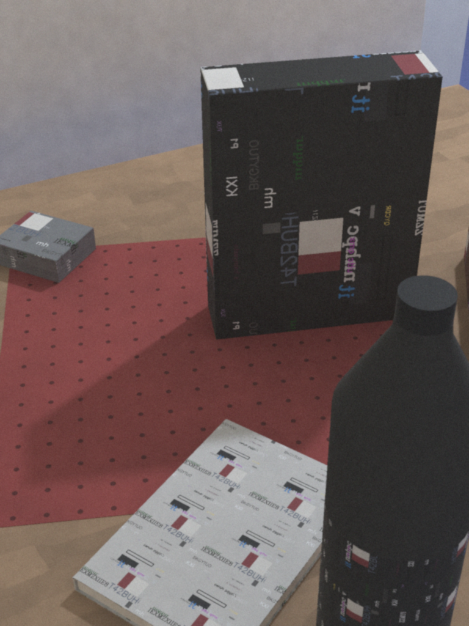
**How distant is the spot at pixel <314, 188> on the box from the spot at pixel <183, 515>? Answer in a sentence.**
My estimate is 0.31 m.

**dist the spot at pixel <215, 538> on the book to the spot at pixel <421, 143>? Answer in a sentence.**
It's about 0.385 m.

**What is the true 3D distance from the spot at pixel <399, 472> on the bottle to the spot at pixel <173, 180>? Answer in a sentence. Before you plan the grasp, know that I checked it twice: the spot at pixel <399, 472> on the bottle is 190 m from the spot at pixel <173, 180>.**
About 0.758 m, going by the photo. Is 190 m a typo?

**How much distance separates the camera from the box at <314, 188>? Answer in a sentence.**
It's 0.866 m away.

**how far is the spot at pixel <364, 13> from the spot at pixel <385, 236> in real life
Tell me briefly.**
roughly 0.63 m

